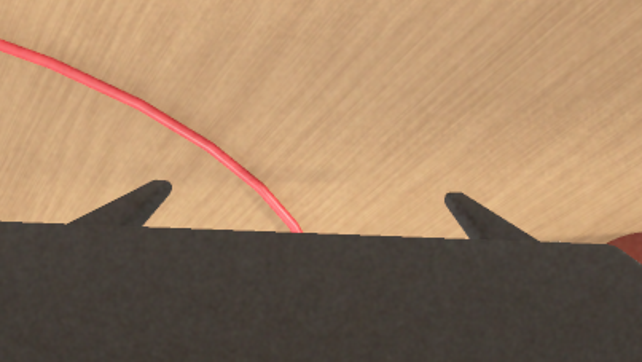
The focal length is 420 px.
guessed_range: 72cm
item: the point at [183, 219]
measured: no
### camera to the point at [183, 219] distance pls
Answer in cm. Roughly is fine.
The camera depth at the point at [183, 219] is 19cm.

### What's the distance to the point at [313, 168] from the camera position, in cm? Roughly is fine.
The camera depth at the point at [313, 168] is 17cm.

